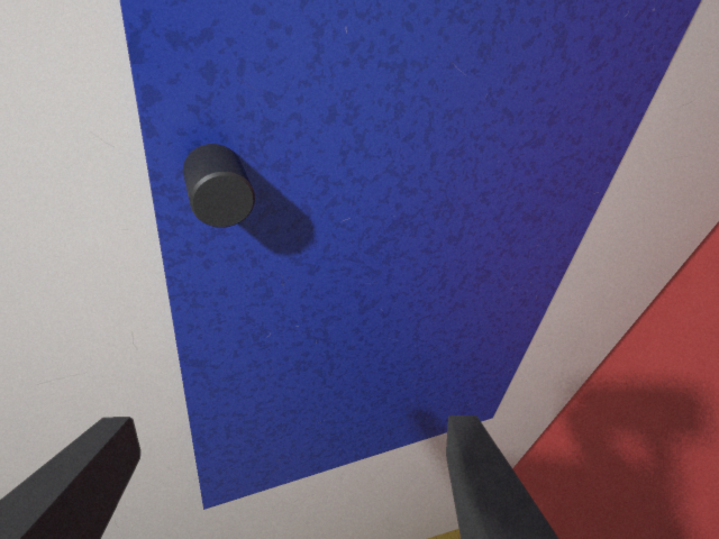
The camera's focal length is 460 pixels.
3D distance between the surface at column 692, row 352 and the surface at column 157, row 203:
54 cm.
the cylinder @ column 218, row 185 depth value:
17.2 cm.
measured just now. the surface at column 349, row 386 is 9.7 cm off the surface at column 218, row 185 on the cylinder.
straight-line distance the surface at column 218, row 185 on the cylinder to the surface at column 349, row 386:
9.7 cm.
